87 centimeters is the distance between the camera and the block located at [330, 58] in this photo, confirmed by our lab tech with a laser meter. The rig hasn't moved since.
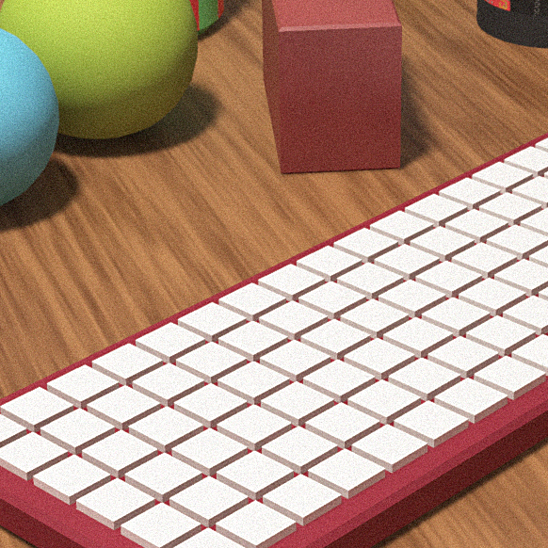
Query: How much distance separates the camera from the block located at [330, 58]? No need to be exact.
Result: 87 centimeters.
